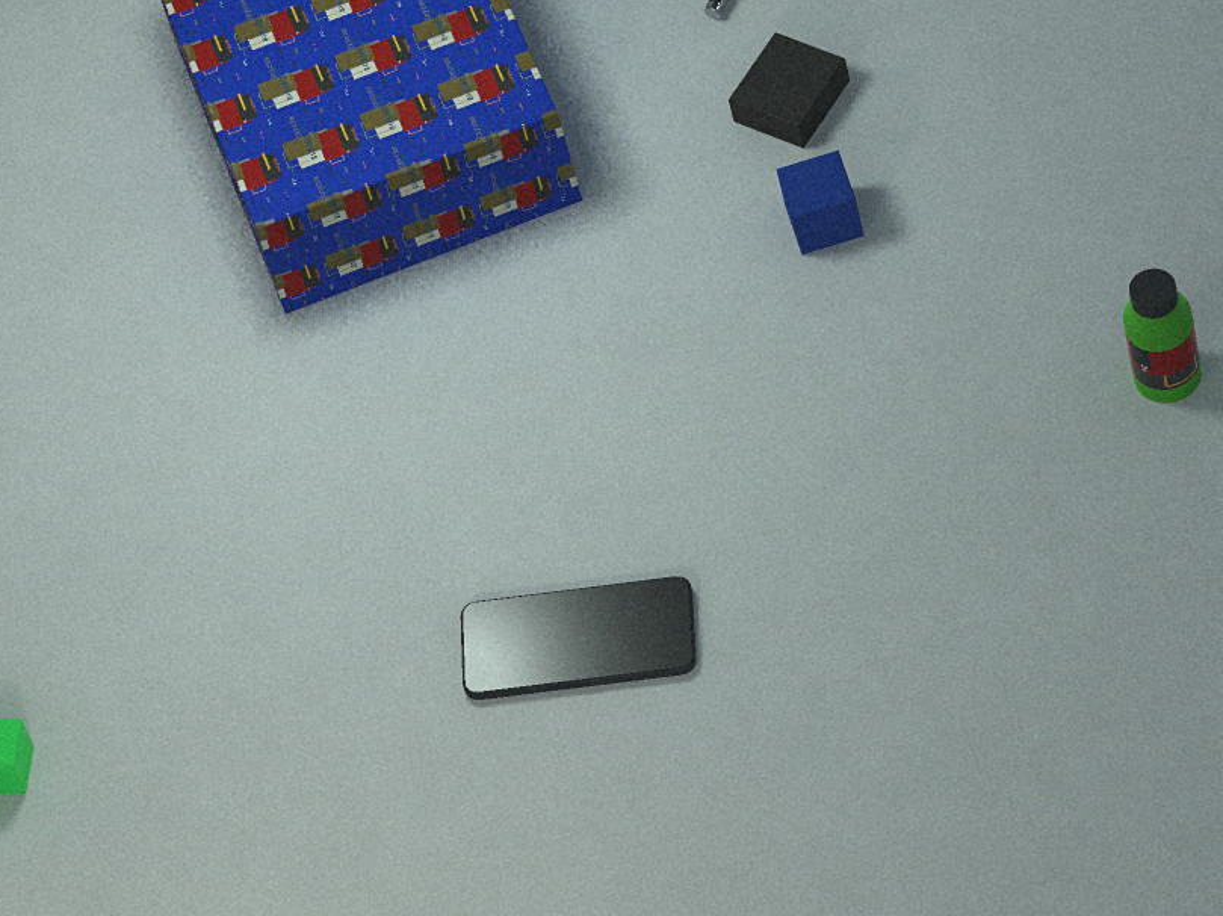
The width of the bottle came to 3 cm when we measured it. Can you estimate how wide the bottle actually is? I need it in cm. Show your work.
Actual size = 3.0 cm (your figure)
So the width is 3.0 cm.
